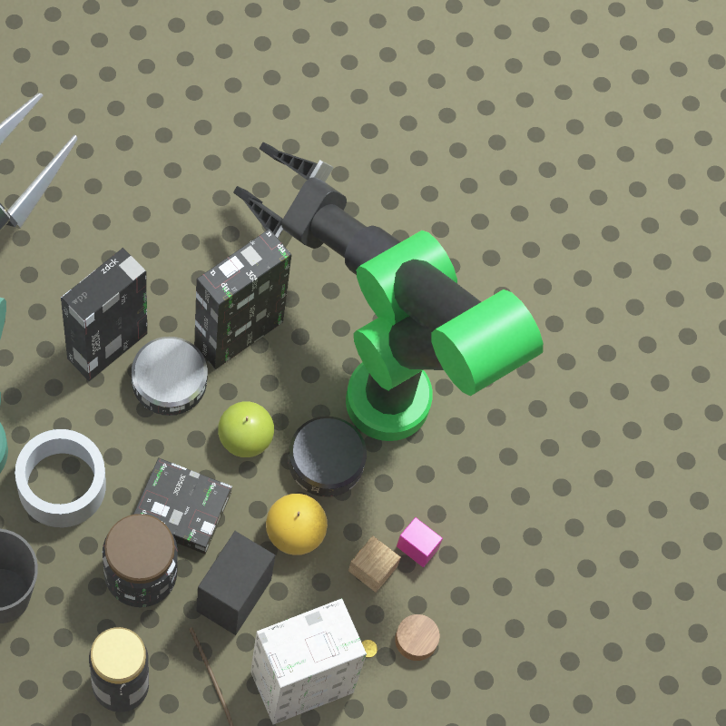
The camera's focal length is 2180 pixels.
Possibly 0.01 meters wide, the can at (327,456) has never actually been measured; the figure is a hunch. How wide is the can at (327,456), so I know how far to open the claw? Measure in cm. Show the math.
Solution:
Depth ≈ 238.8 cm
Edge pixels: (290, 447), (364, 465)
Size in pixels = √((364 − 290)² + (465 − 447)²) = 76 px
Actual size = depth × size in pixels ÷ focal length = 238.8 × 76 ÷ 2180 = 8.3 cm
